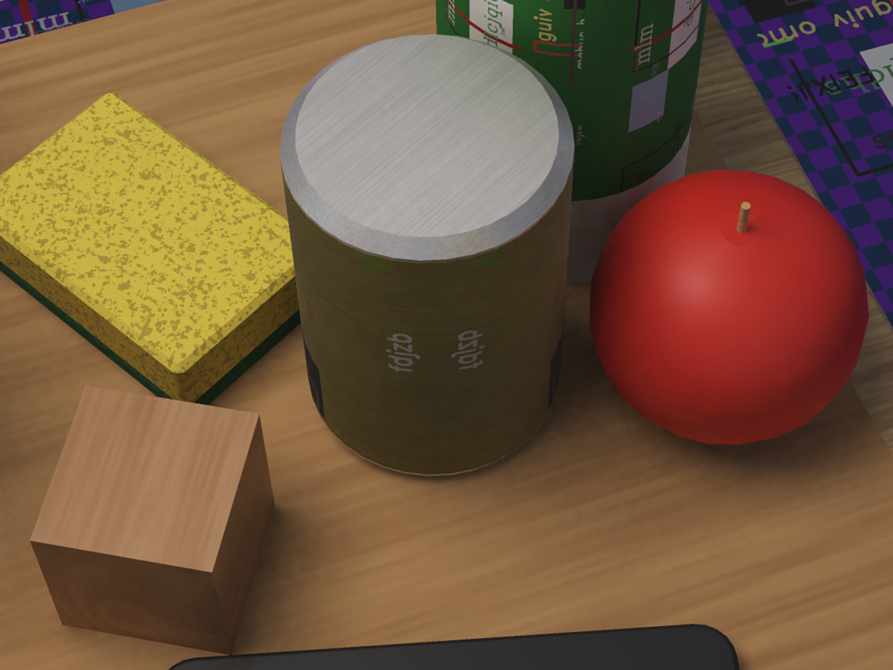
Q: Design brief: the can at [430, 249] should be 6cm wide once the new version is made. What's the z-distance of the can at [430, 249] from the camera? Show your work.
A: Real size ≈ 7.1 cm
Endpoints: (292, 254), (567, 254)
Apparent size = 567 − 292 = 275 px
Focal length ≈ 1980 px
Depth = focal length × real size / apparent size = 1980 × 7.1 / 275 = 51.1 cm
